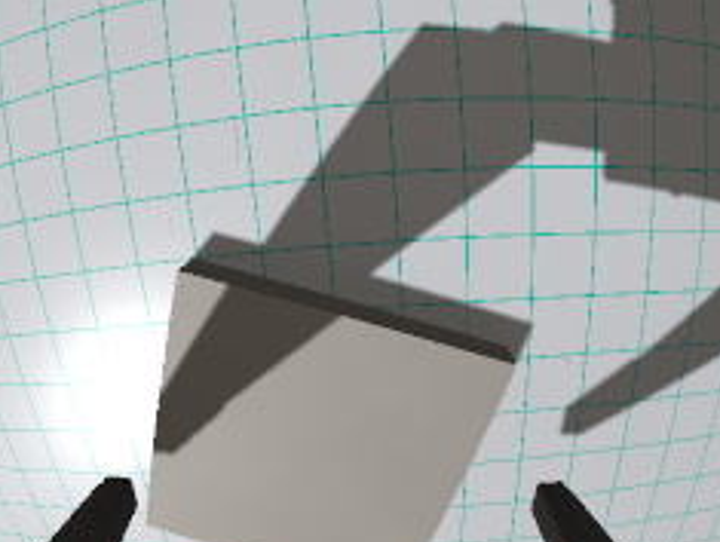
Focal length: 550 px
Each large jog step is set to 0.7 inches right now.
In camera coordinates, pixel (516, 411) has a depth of 4.8 inches.
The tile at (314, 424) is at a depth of 4.4 inches.
